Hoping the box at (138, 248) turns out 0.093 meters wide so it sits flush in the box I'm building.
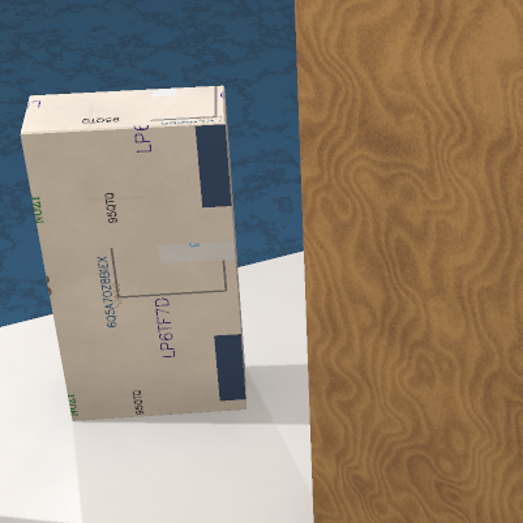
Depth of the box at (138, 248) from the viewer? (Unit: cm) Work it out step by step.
Real size: about 9.6 cm
Edges: (43, 259), (235, 245)
Size in pixels = sqrt((235 - 43)^2 + (259 - 245)^2) = 193 px
Focal length: about 1270 px
Depth = focal length * real size / size in pixels = 1270 * 9.6 / 193 = 63.2 cm
